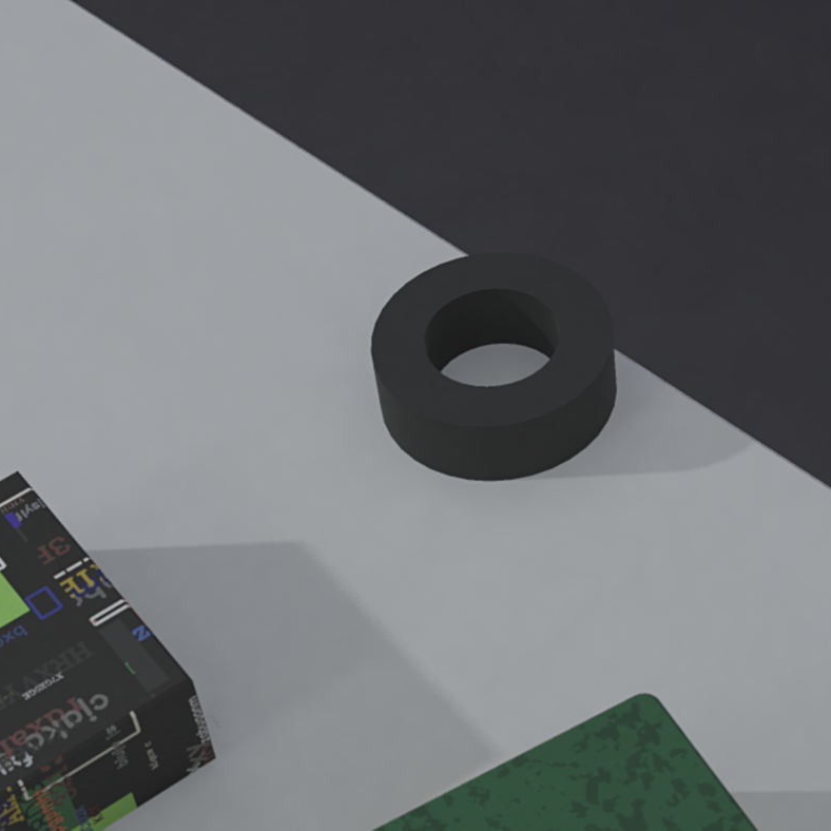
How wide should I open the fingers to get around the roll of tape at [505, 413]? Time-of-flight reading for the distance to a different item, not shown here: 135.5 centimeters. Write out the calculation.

Depth ≈ 55.8 cm
Opposite edges: (375, 375), (613, 358)
Apparent size = √((613 − 375)² + (375 − 358)²) = 239 px
Focal length ≈ 2400 px
Real size = depth × apparent size / focal length = 55.8 × 239 / 2400 = 5.6 cm
